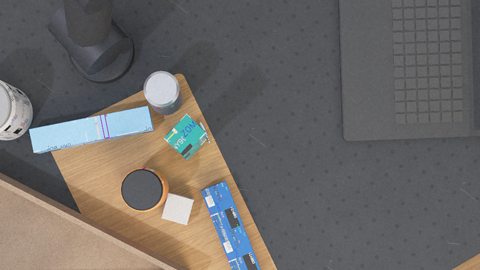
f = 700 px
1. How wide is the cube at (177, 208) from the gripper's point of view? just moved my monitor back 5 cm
4.2 cm
